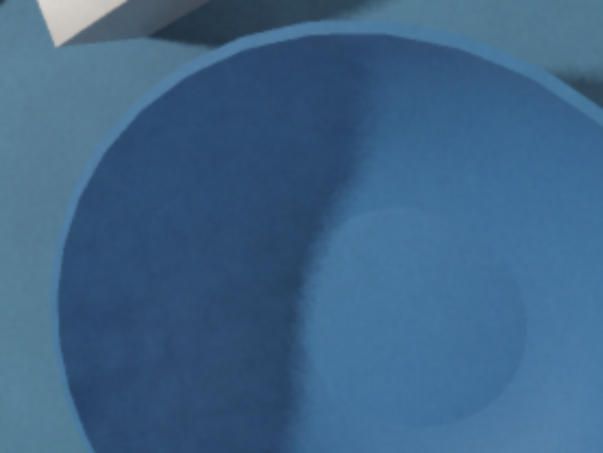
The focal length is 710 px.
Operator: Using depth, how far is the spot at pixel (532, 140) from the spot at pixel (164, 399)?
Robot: 15 cm
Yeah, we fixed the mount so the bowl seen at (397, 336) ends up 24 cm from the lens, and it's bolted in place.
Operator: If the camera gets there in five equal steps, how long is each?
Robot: 4.8 cm
